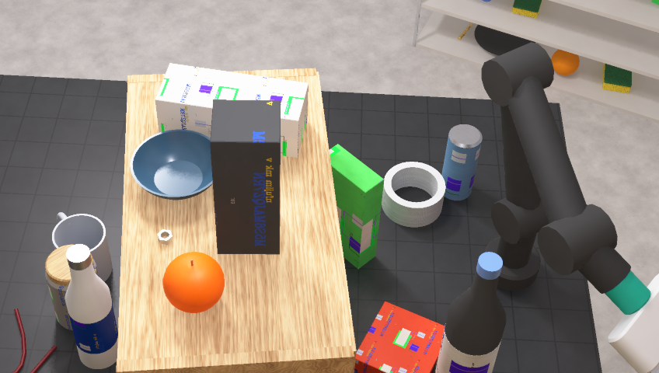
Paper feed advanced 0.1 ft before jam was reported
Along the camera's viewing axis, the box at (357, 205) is 5.1 ft out.
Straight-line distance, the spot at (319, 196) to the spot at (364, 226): 0.8 ft.
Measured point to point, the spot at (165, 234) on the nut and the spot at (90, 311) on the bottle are 0.7 ft apart.
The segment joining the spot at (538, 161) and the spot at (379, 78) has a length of 5.1 ft.
